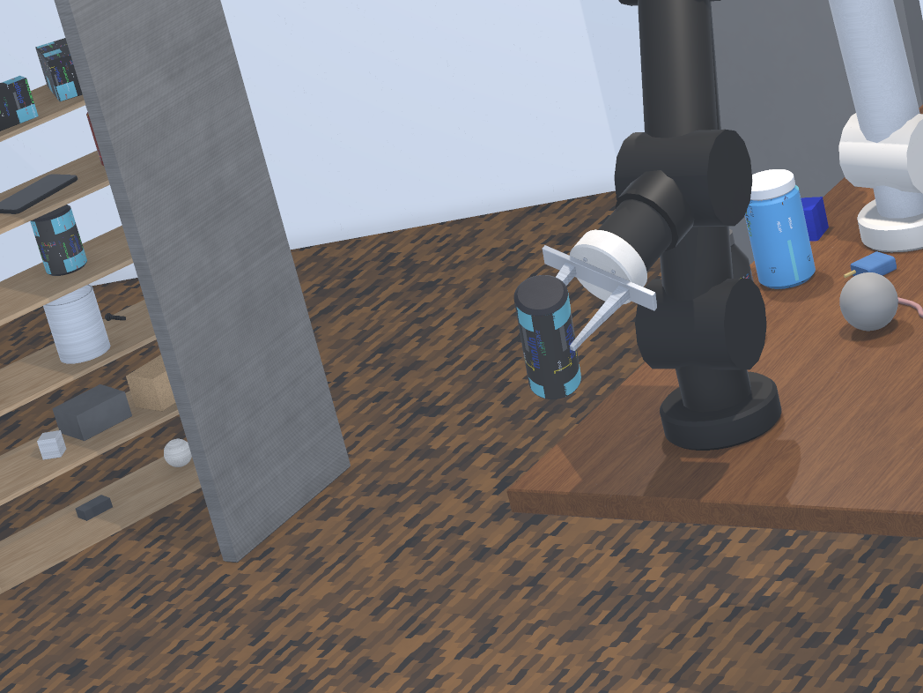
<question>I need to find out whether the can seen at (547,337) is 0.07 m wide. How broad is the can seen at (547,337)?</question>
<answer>0.05 m.</answer>
